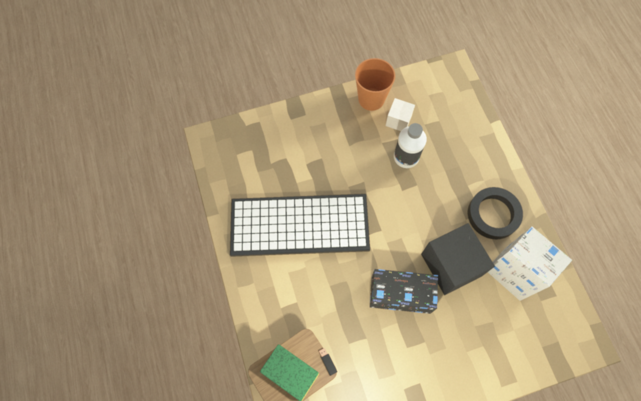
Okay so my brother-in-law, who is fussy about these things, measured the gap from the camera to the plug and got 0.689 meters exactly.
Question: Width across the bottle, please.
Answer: 0.041 meters

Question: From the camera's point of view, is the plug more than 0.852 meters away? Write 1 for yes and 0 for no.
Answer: 0

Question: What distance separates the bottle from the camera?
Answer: Depth: 0.796 meters.

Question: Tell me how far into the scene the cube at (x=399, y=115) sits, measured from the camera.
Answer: Depth: 0.857 meters.

